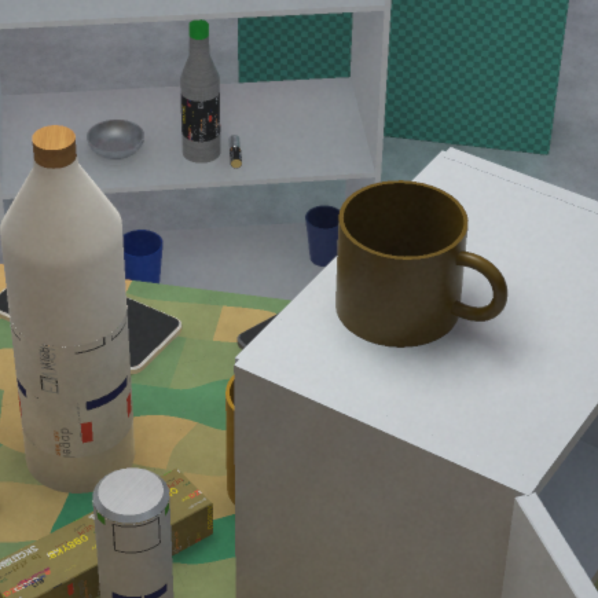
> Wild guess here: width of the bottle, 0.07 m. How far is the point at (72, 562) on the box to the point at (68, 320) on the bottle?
0.18 m
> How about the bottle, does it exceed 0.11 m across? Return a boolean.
False
